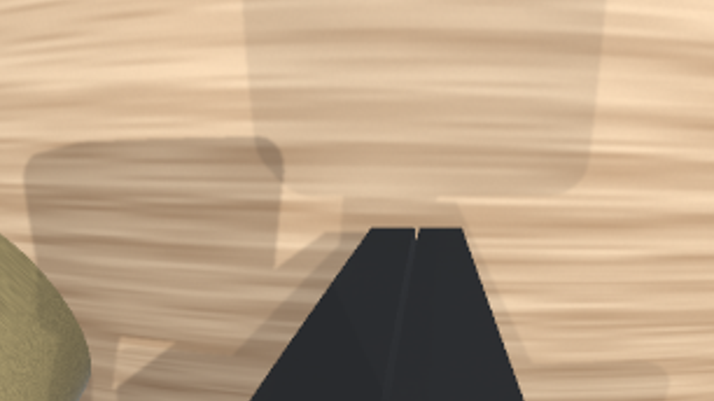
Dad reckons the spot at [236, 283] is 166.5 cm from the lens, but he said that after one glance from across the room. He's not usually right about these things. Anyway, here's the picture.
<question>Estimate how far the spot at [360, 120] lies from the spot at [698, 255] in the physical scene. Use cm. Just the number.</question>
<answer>7.6</answer>
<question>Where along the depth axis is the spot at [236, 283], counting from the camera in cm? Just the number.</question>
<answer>13.8</answer>
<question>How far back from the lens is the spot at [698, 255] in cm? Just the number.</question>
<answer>11.4</answer>
